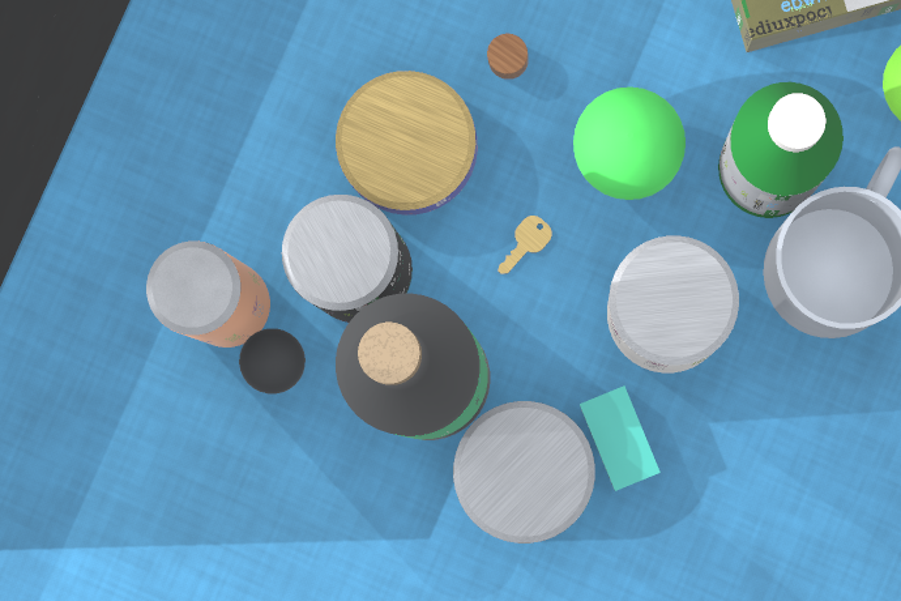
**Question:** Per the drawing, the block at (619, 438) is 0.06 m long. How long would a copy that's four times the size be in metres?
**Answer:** 0.24 m.

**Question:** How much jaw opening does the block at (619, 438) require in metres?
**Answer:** About 0.03 m.

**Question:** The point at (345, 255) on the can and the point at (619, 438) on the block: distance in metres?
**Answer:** About 0.22 m.

